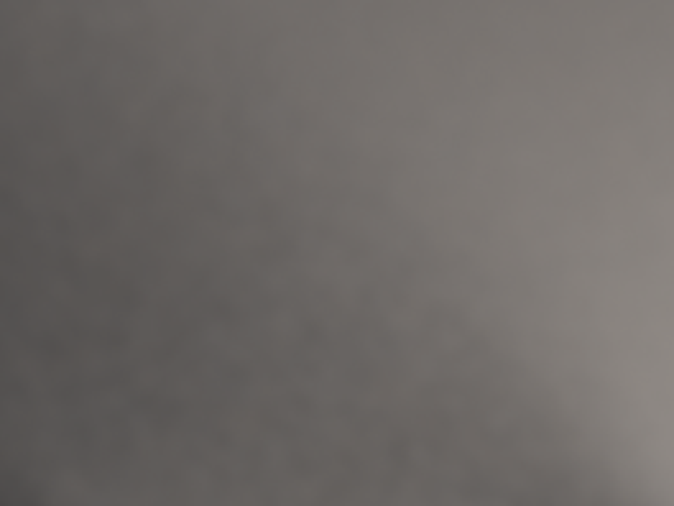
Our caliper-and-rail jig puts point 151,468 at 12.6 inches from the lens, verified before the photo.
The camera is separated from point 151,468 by 12.6 inches.
